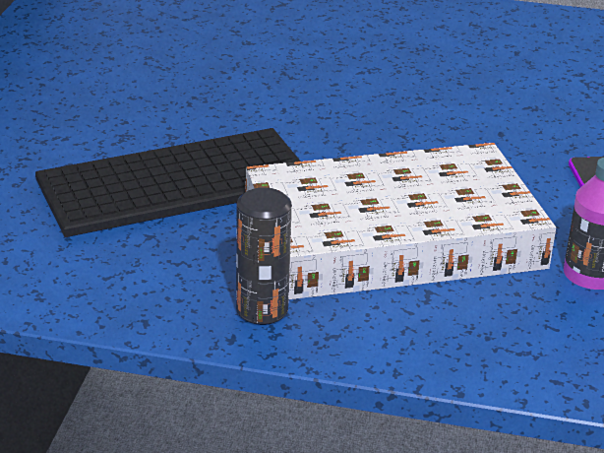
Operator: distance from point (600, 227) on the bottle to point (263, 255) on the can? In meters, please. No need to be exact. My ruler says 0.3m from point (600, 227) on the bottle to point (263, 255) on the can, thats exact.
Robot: 0.3m
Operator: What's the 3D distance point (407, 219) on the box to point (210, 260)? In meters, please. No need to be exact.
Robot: 0.2m
